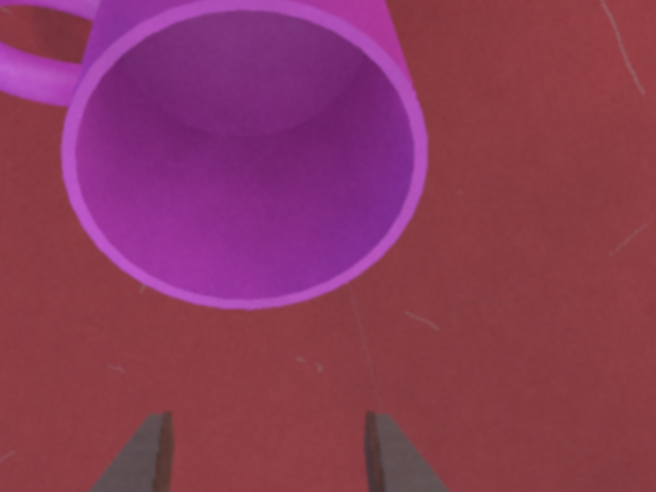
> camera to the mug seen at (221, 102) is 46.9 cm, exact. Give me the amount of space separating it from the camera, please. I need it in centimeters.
46.9 cm, going by the figure you gave.
